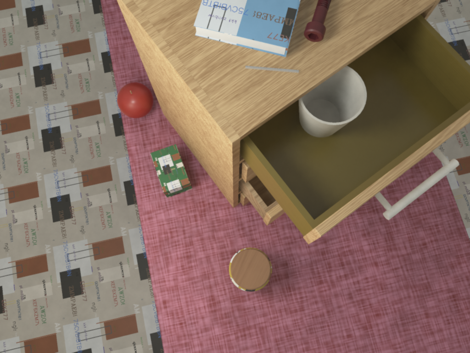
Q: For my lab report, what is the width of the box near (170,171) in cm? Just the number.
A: 5.6
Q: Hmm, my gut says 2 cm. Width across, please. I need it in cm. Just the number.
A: 5.6
